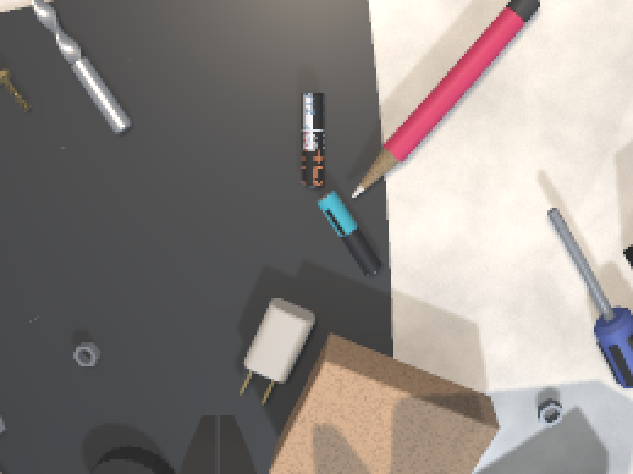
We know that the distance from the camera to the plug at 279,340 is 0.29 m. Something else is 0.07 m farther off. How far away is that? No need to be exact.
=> 0.36 m.
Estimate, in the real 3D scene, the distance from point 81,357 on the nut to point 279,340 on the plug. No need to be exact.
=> Approximately 0.11 m.
